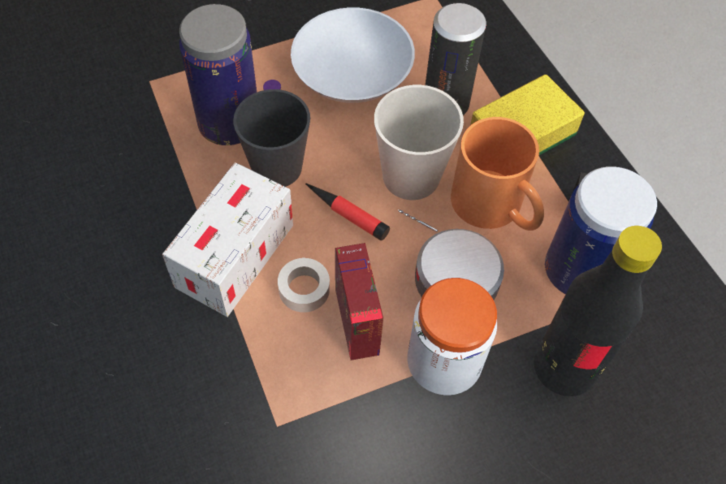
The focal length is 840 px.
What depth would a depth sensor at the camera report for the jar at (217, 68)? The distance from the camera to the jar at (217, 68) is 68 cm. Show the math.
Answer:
Distance ≈ 68.0 cm (from the question)
So the depth is 68.0 cm.
